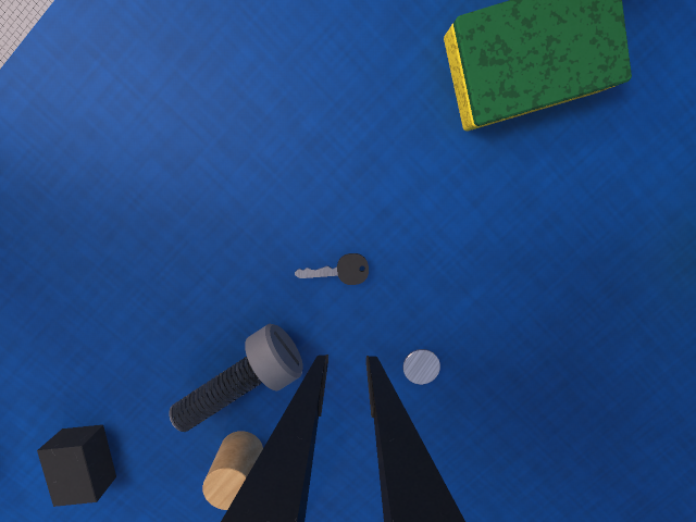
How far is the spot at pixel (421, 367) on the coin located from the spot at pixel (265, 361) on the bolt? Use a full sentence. Going straight from the spot at pixel (421, 367) on the coin to the spot at pixel (265, 361) on the bolt covers 10.6 cm.
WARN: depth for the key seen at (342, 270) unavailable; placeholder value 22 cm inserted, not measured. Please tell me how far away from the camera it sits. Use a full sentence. The range from the camera to the key seen at (342, 270) is 23.7 cm.
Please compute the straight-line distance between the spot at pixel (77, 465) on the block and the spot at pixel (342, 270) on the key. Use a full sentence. The vector from the spot at pixel (77, 465) on the block to the spot at pixel (342, 270) on the key has a length of 21.1 cm.
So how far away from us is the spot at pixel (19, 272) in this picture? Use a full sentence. The spot at pixel (19, 272) is at a depth of 23.5 cm.
